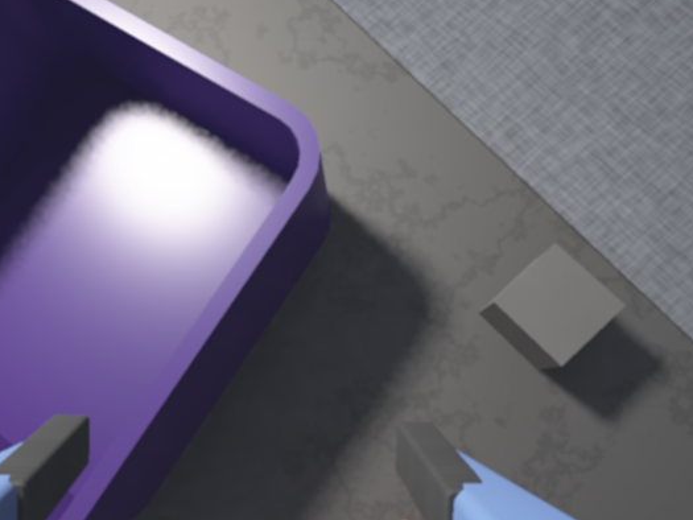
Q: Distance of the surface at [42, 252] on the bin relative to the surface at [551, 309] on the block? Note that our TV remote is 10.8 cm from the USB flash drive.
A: Roughly 23.4 cm.
